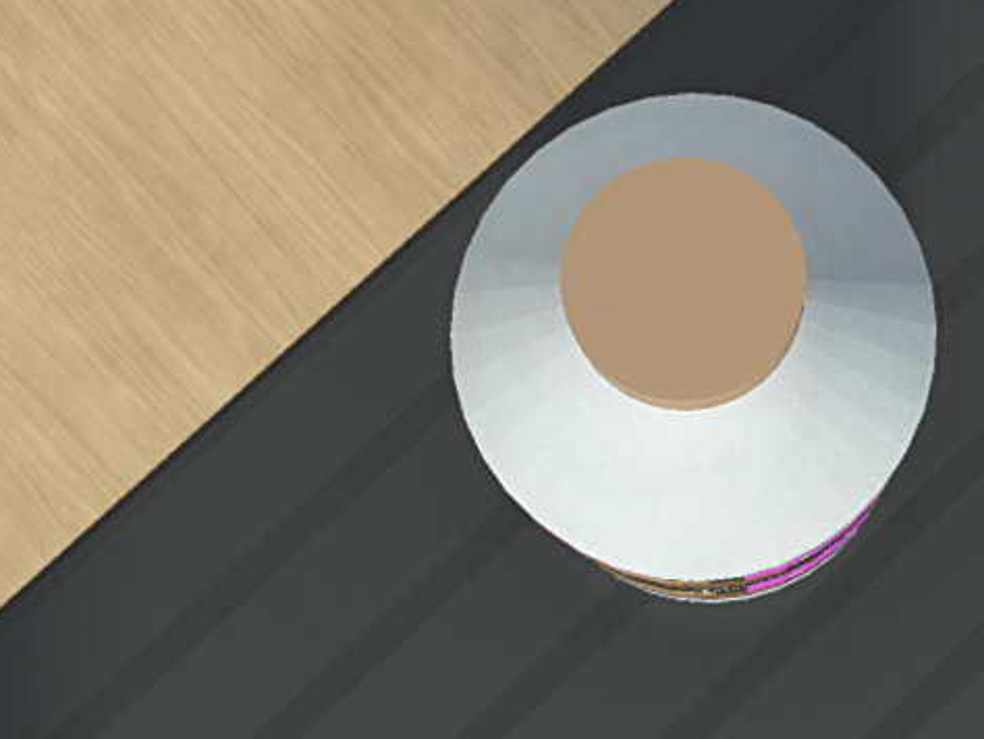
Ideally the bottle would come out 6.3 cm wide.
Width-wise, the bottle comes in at 6.7 cm.
